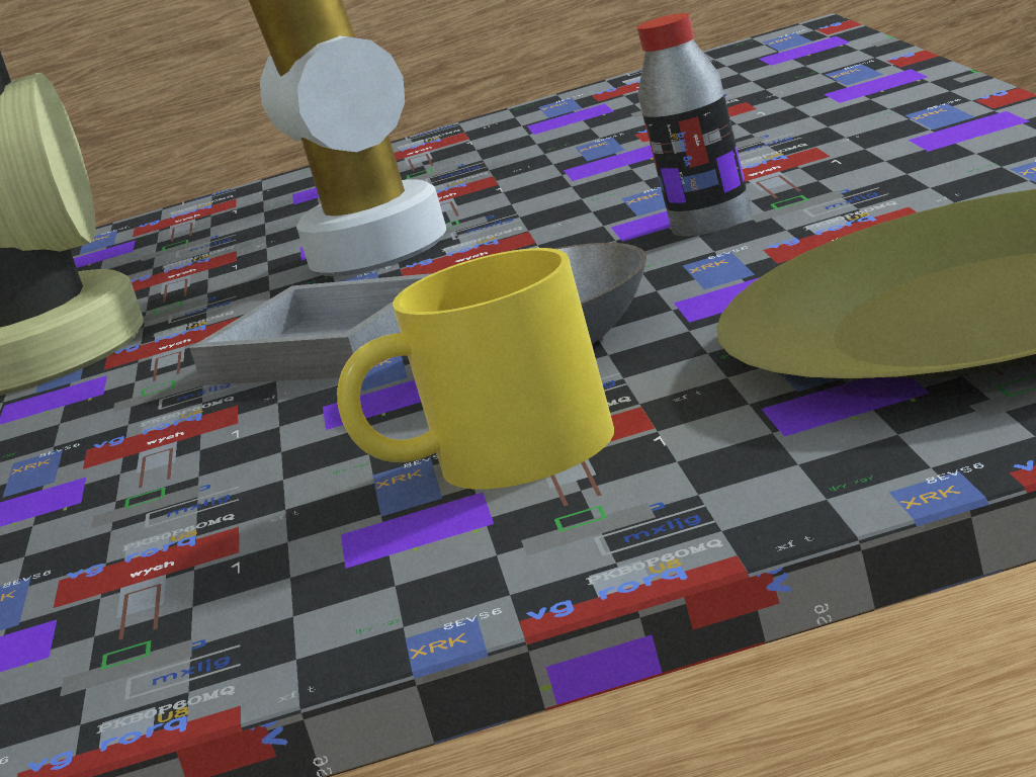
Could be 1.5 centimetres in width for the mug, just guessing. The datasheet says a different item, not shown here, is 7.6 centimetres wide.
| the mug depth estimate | 87.4 centimetres |
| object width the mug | 11.1 centimetres |
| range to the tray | 122.8 centimetres |
